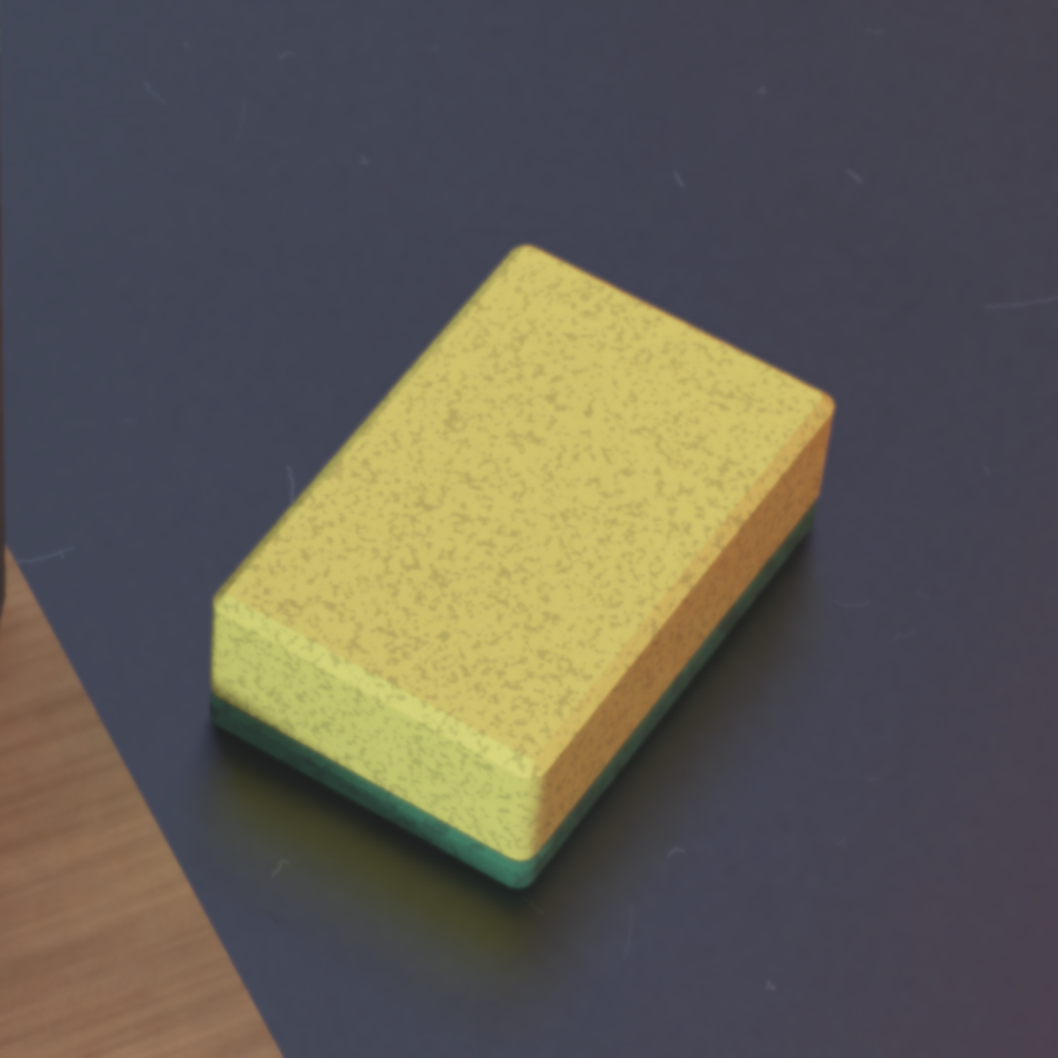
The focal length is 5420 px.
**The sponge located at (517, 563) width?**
62mm

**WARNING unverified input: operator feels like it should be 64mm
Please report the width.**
62mm

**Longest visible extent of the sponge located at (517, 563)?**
91mm

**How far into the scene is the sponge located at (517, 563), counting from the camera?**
795mm

